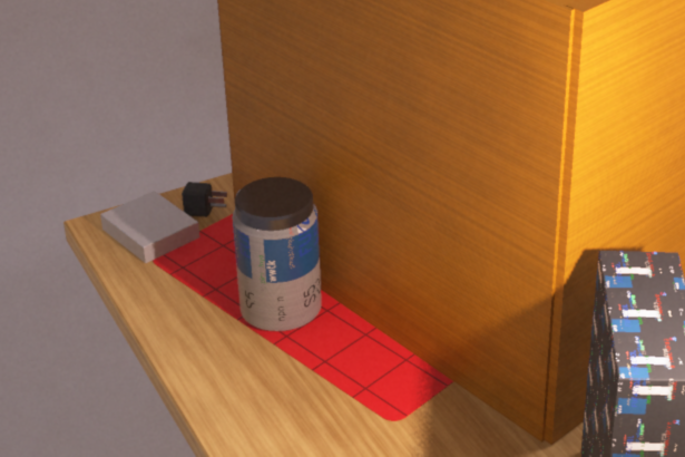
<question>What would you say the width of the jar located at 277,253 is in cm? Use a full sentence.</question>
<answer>In reality, the jar located at 277,253 is 7.8 centimeters wide.</answer>
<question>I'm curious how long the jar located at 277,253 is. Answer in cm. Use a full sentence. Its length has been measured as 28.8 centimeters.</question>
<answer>The true length of the jar located at 277,253, not its pixel size, is 28.8 centimeters.</answer>
